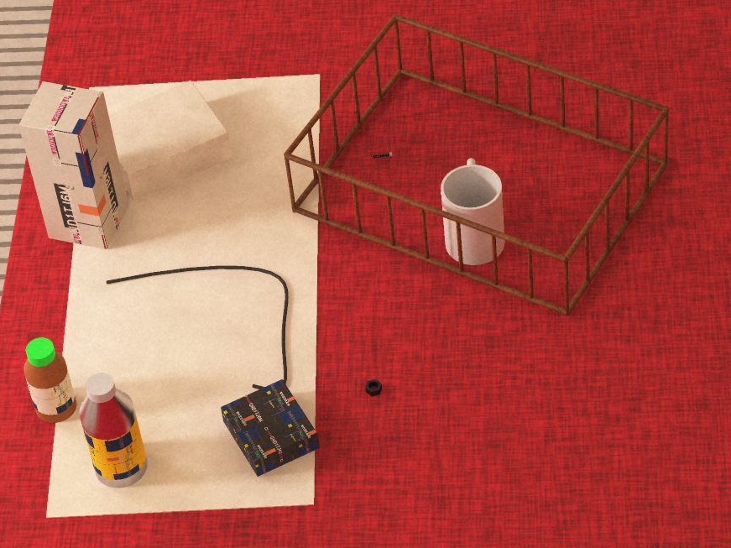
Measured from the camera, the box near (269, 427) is 265 cm away.
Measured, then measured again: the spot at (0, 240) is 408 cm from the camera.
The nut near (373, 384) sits 271 cm from the camera.
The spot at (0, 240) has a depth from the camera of 408 cm.
